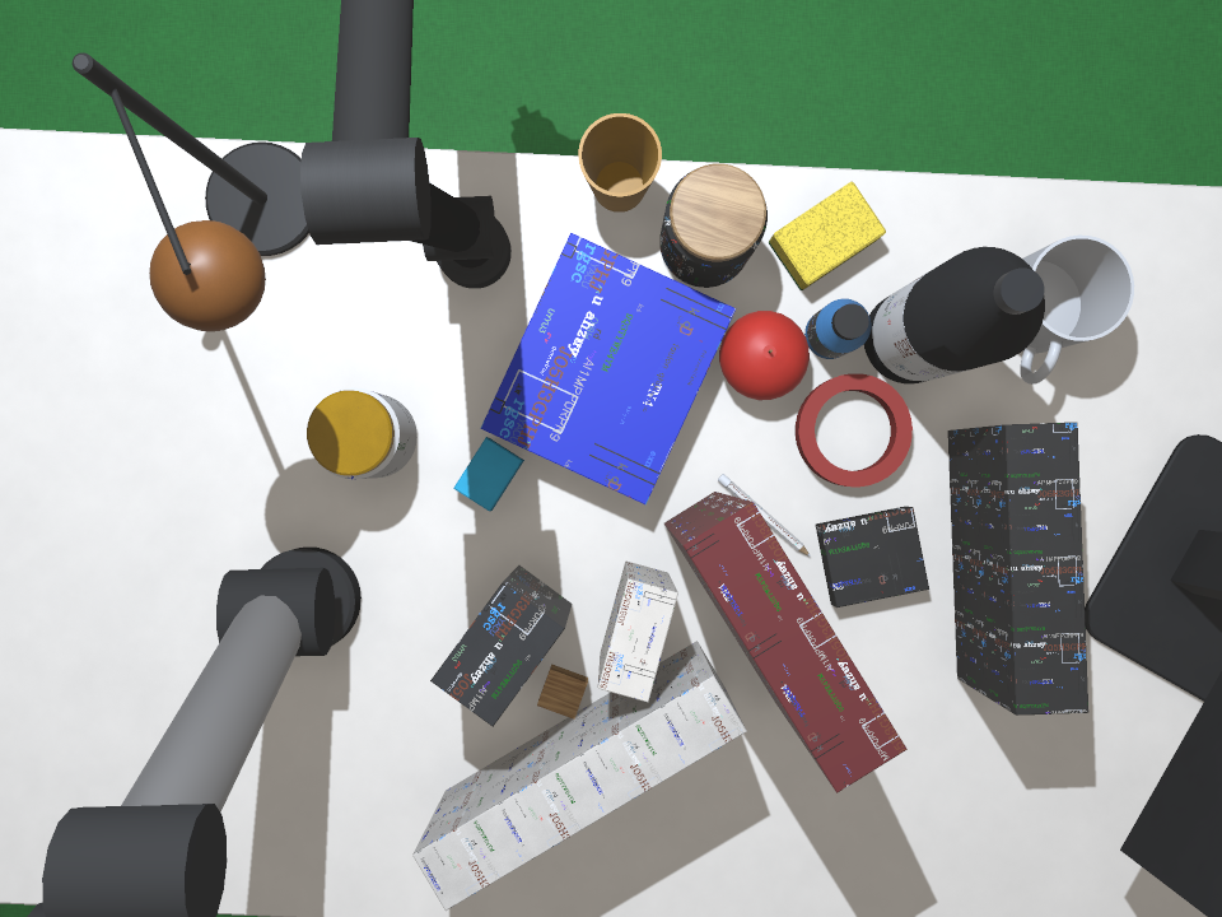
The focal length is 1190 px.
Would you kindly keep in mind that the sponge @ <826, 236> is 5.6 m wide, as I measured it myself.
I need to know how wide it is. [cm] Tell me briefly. About 5.6 centimeters, going by the photo. Is 5.6 m a typo?
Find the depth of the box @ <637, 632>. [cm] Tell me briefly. Approximately 94.8 centimeters.
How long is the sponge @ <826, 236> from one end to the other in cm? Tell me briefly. 9.4 centimeters, roughly.
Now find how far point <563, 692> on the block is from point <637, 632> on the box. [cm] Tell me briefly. Roughly 18.1 centimeters.
